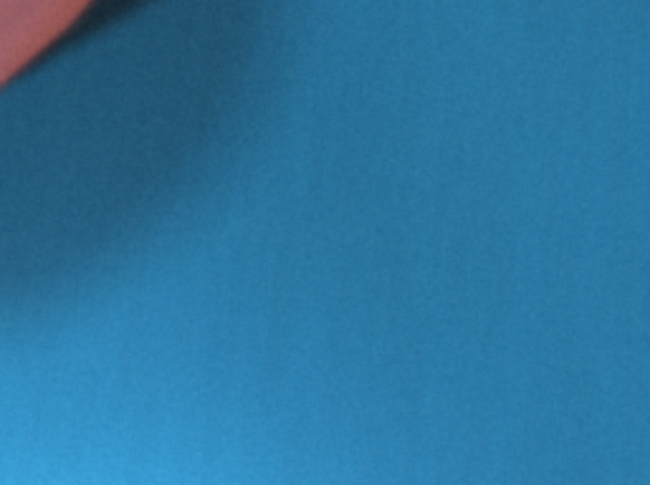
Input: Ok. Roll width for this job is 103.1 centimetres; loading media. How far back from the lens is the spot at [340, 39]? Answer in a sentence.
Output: The camera is separated from the spot at [340, 39] by 13.3 centimetres.
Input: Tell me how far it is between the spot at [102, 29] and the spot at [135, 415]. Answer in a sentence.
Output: Going straight from the spot at [102, 29] to the spot at [135, 415] covers 3.6 centimetres.
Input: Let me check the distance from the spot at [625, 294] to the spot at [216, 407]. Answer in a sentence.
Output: A straight line from the spot at [625, 294] to the spot at [216, 407] would be 3.4 centimetres long.
